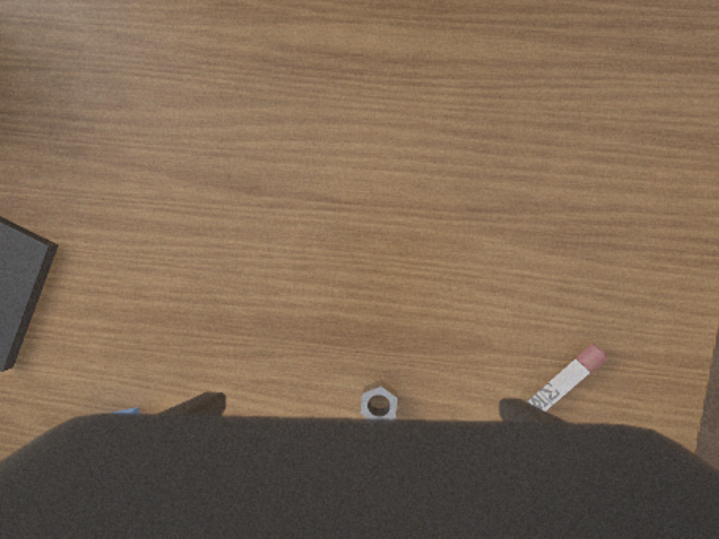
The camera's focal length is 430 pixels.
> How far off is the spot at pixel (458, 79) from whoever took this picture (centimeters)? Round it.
19
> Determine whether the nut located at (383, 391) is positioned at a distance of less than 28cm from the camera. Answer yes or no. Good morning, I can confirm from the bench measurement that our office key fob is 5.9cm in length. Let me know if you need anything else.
Yes.
